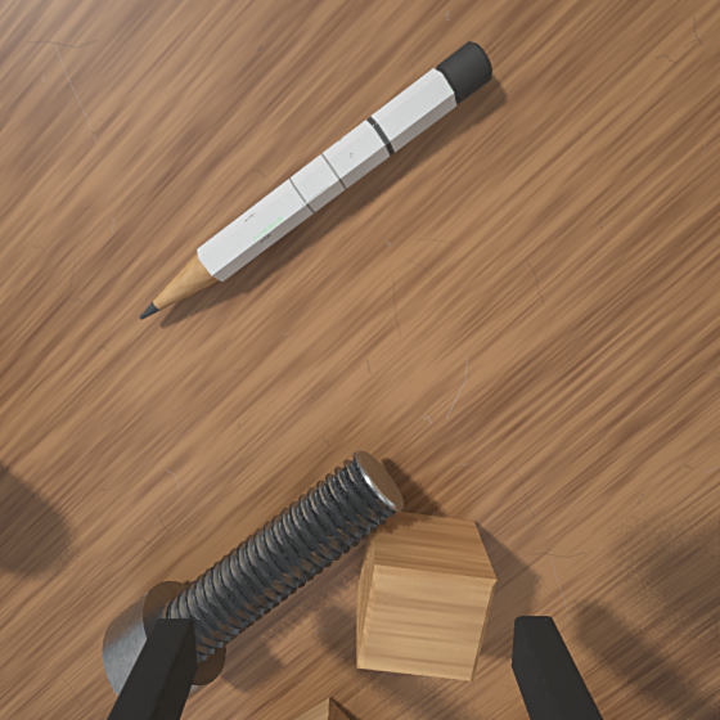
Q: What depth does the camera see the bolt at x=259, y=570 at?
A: That's 14.8 centimetres.
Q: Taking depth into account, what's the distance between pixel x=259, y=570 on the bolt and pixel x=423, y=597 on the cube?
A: approx 4.3 centimetres
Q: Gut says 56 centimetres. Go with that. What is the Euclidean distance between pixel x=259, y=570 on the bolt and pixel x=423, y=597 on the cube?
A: Close to 4.3 centimetres.
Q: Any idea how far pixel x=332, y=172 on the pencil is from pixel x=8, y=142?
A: Around 8.3 centimetres, point to point.
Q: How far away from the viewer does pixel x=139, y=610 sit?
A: It's roughly 15.4 centimetres from the lens.
